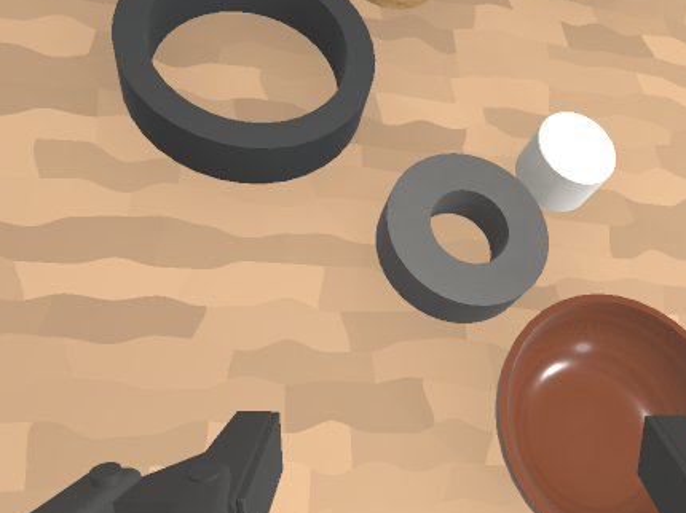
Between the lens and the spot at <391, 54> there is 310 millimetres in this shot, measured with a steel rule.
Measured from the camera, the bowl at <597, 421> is 243 millimetres away.
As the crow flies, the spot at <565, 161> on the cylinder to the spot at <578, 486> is 131 millimetres.
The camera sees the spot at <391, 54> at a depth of 310 millimetres.
